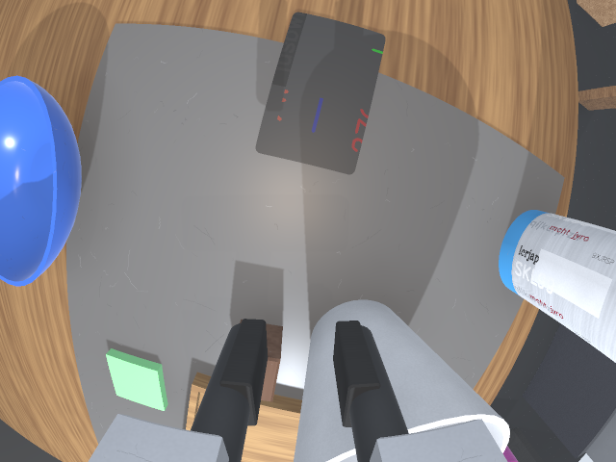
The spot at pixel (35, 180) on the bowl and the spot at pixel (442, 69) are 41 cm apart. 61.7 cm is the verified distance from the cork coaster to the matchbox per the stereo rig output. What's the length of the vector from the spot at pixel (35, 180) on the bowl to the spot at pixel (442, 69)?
41 cm
